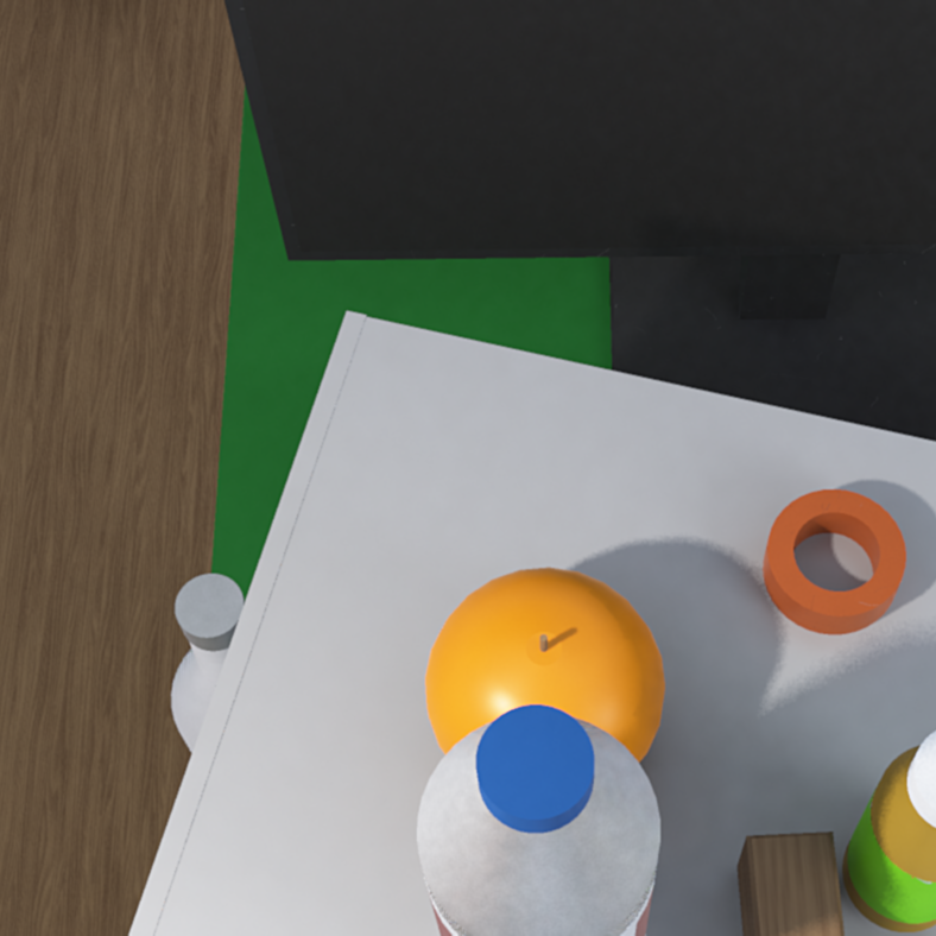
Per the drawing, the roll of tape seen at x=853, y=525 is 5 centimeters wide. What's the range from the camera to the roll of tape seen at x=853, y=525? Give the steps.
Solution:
Actual size ≈ 5.0 cm, as given
Opposite edges: (768, 543), (899, 580)
Apparent size = √((899 − 768)² + (580 − 543)²) = 136 px
Focal length ≈ 1920 px
Distance from the camera = focal length × actual size ÷ apparent size = 1920 × 5.0 ÷ 136 = 70.6 cm
